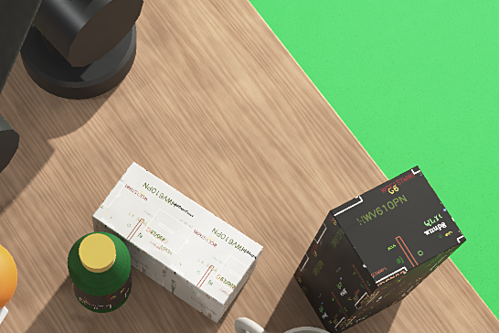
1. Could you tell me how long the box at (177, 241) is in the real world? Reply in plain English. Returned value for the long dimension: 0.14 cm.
I think there's been a mix-up: it looks like 0.14 m, not 0.14 cm.
